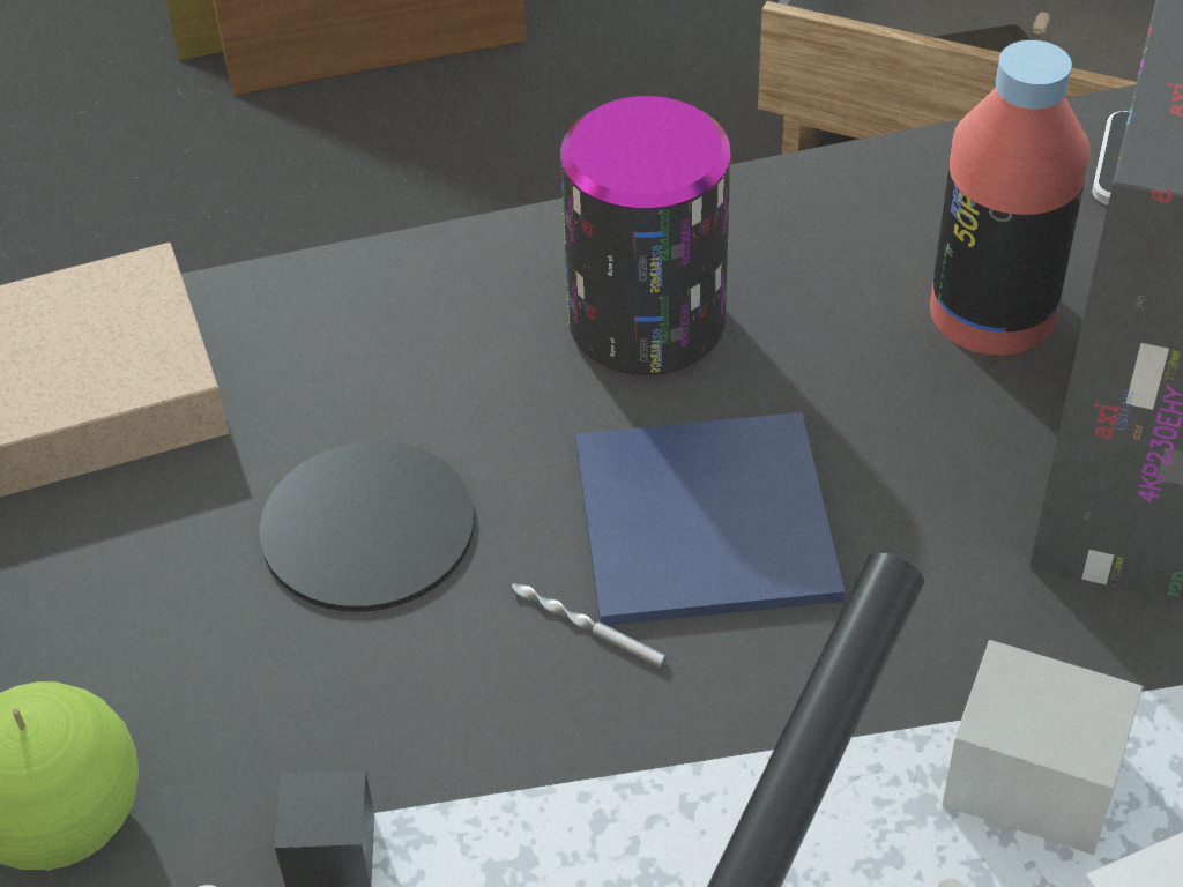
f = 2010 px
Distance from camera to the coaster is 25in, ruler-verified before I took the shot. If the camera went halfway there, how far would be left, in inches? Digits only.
12.5
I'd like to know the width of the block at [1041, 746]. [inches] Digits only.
1.7
